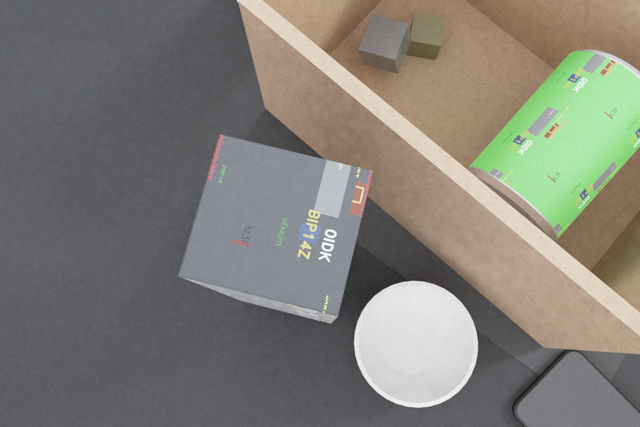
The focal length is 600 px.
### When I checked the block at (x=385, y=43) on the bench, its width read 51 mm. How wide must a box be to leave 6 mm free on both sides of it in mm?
63 mm

